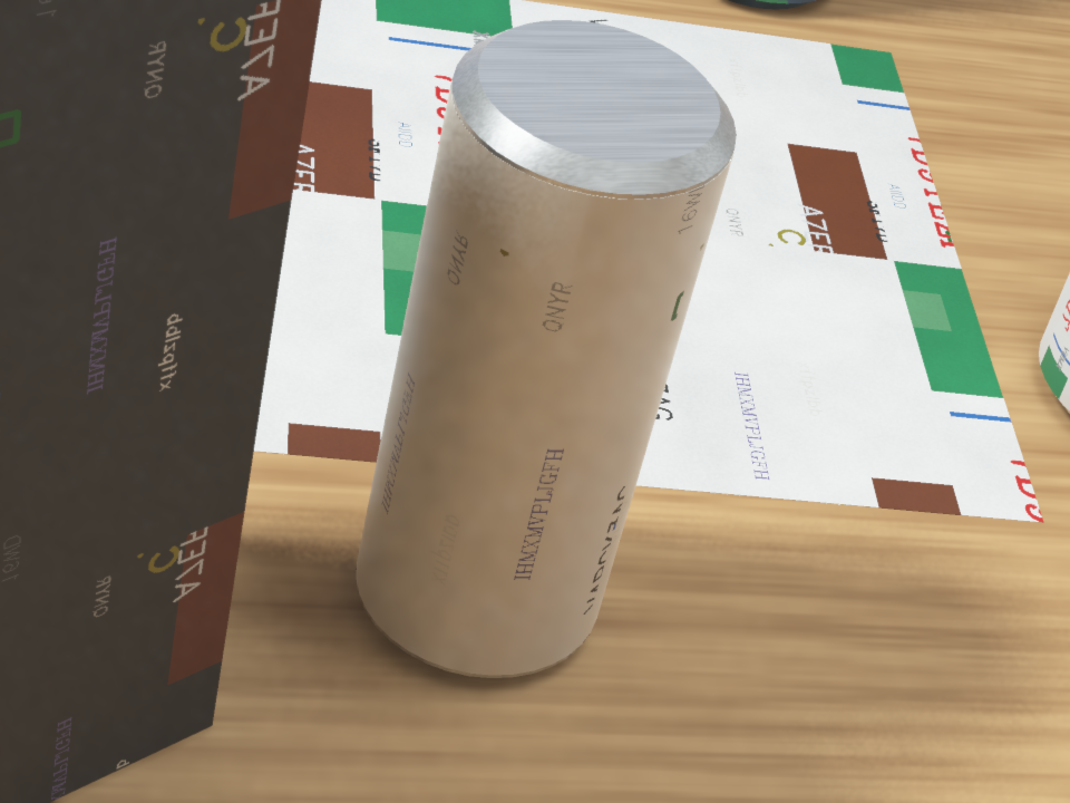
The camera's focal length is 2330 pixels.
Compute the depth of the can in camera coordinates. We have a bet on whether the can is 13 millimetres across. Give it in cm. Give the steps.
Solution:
Actual span ~ 5.2 cm
Endpoints: (404, 323), (668, 376)
Span in pixels = sqrt((668 - 404)**2 + (376 - 323)**2) = 269 px
Depth = focal length * actual span / span in pixels = 2330 * 5.2 / 269 = 45.0 cm
